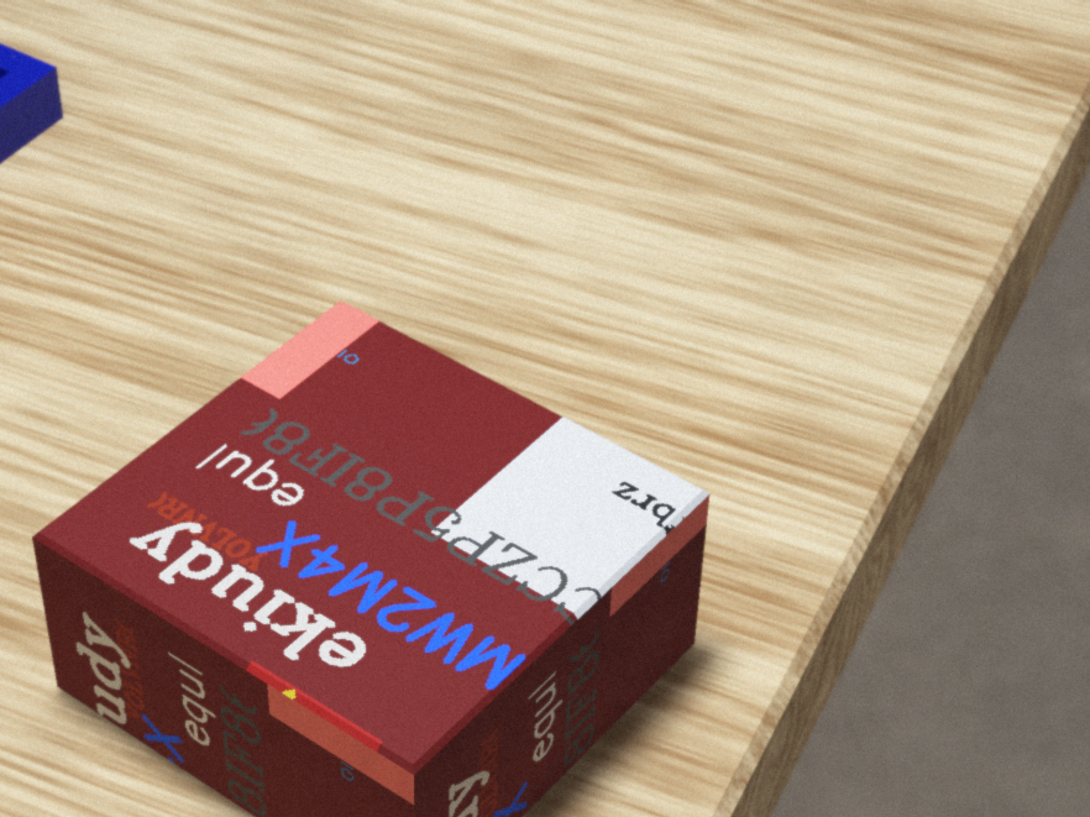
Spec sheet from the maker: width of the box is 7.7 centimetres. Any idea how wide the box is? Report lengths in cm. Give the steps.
True size ≈ 7.7 cm (from the question)
Answer: 7.7 cm
